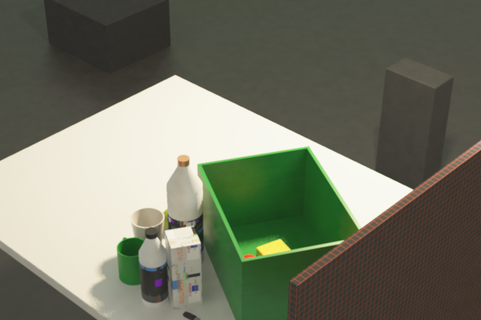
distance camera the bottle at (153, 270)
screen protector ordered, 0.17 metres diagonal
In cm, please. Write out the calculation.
Real size ≈ 6.3 cm
Edge pixels: (140, 268), (167, 266)
Apparent size = √((167 − 140)² + (268 − 266)²) = 27 px
Focal length ≈ 970 px
Depth = focal length × real size / apparent size = 970 × 6.3 / 27 = 226.3 cm
